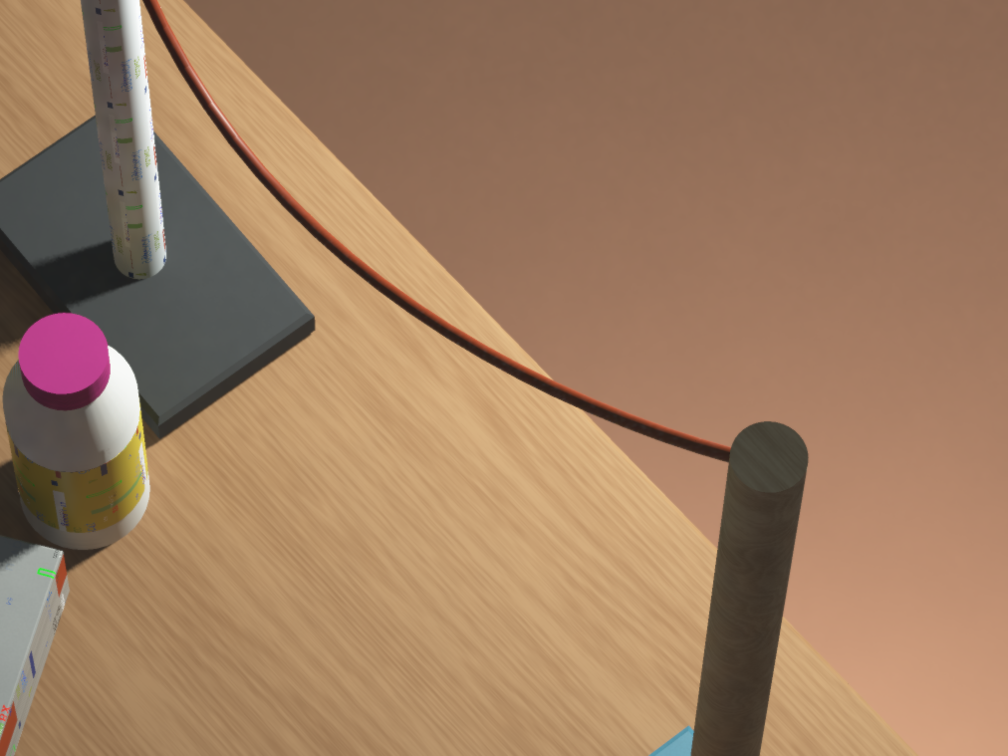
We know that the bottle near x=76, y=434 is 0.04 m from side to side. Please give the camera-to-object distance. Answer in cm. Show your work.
Actual size = 4.0 cm (given)
Edge pixels: (9, 441), (142, 421)
Size in pixels = √((142 − 9)² + (441 − 421)²) = 134 px
Focal length ≈ 4880 px
Distance = focal length × actual size / size in pixels = 4880 × 4.0 / 134 = 145.7 cm
